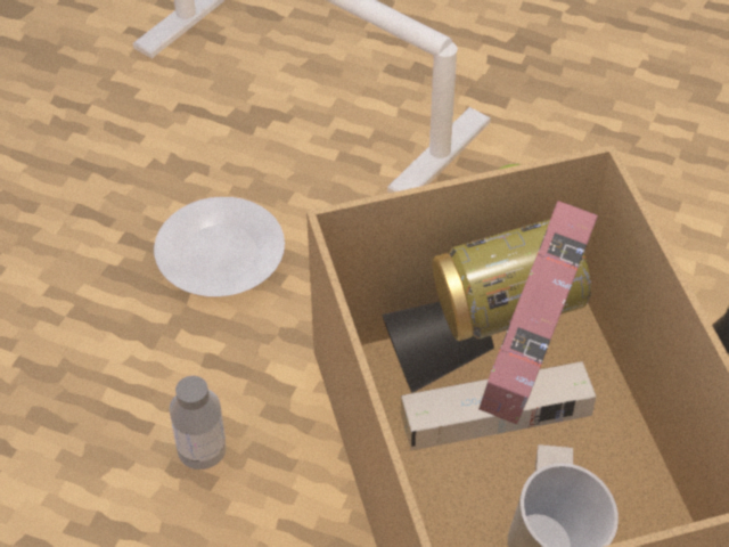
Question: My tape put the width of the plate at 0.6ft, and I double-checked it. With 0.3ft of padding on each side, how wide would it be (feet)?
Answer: 1.2

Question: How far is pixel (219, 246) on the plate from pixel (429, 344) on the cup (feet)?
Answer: 1.3

